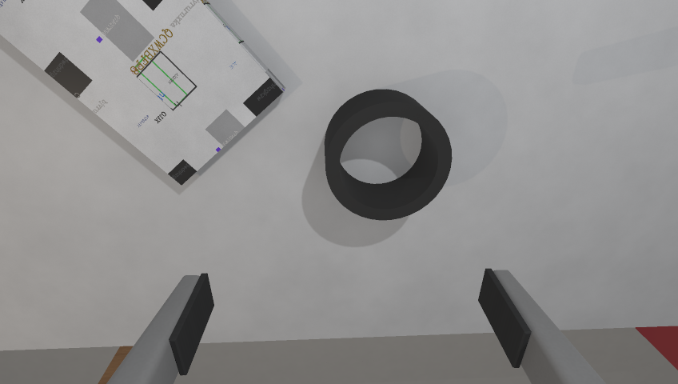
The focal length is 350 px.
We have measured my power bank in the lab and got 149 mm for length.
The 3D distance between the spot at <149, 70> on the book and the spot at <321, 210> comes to 181 mm.
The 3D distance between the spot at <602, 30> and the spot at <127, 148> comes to 400 mm.
